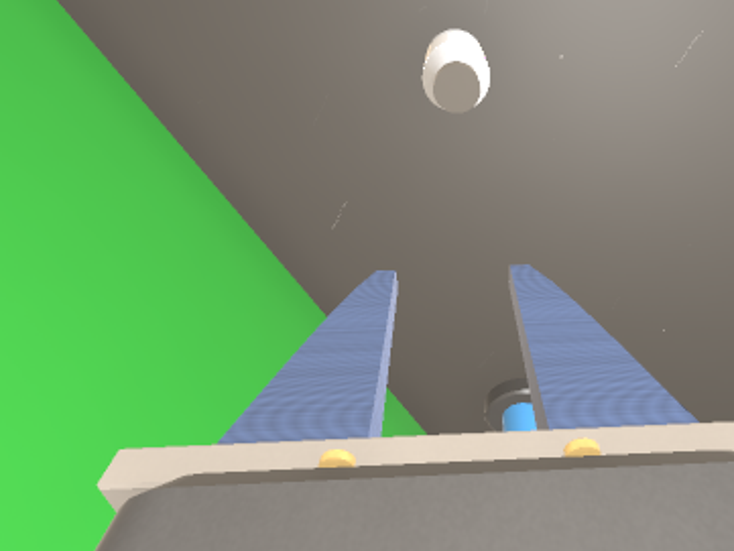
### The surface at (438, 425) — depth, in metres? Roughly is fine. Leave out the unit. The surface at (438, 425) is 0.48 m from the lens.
0.48

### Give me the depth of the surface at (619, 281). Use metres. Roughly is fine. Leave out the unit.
0.34

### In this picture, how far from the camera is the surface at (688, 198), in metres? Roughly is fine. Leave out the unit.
0.29

